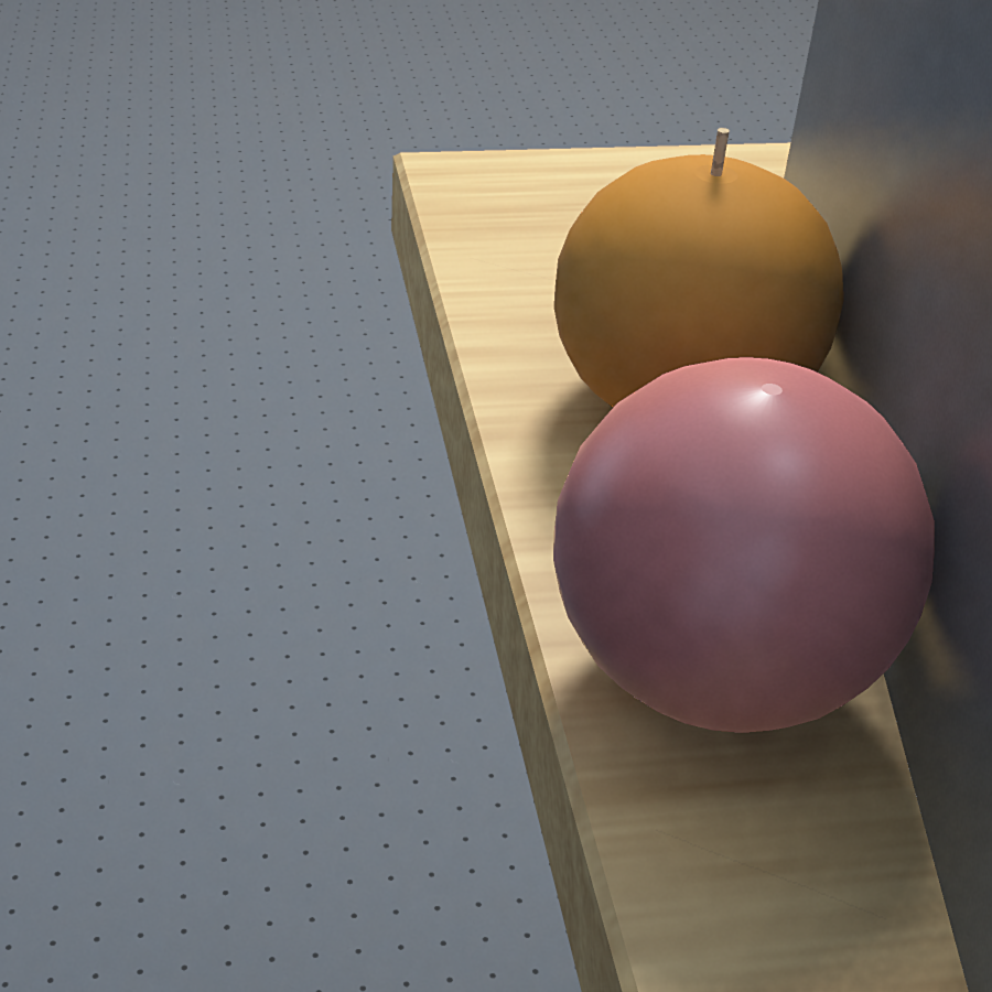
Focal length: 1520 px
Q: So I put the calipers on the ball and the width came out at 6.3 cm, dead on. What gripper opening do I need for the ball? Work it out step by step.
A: True size ≈ 6.3 cm (as stated)
Answer: 6.3 cm
